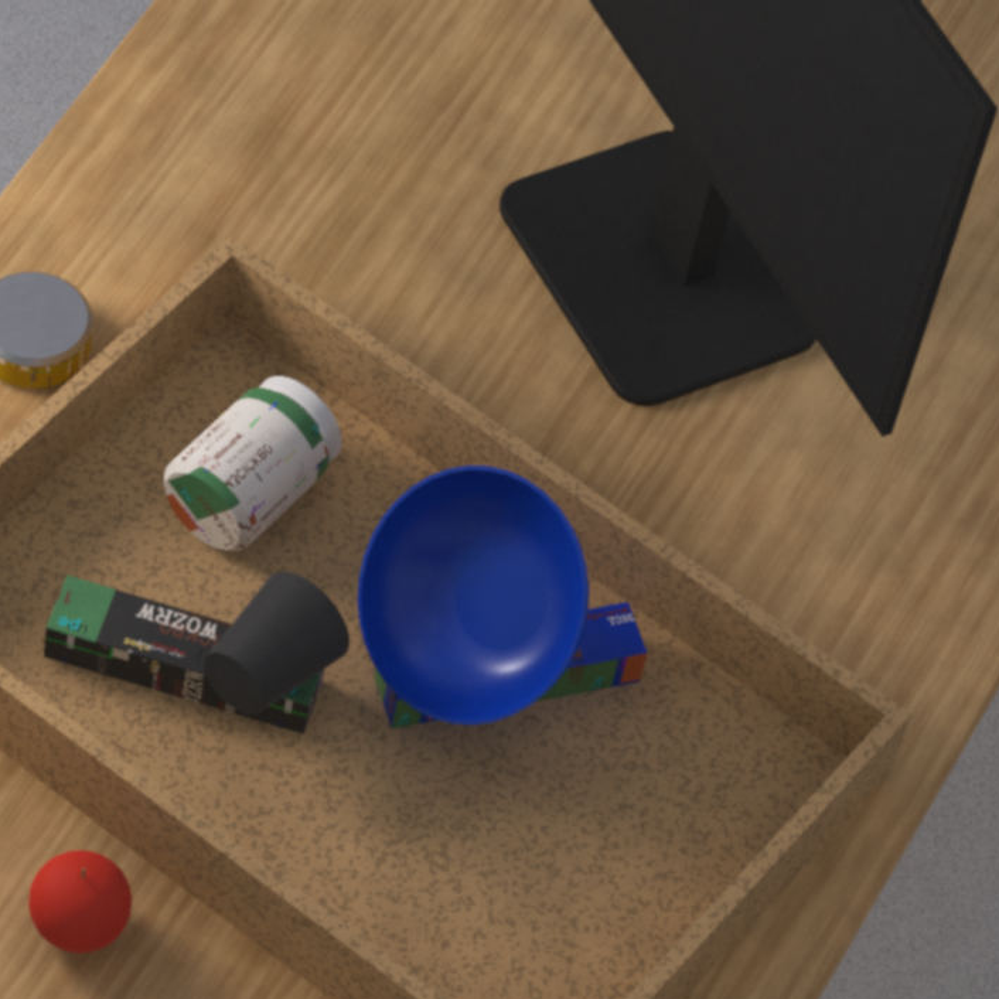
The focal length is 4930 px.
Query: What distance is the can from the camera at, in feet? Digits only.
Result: 11.5
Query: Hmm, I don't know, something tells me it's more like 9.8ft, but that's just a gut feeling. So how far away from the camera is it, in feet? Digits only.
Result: 11.5
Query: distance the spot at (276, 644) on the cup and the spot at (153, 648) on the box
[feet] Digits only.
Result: 0.4
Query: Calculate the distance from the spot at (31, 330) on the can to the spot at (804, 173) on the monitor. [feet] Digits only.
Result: 1.8
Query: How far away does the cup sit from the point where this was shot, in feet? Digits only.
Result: 10.8
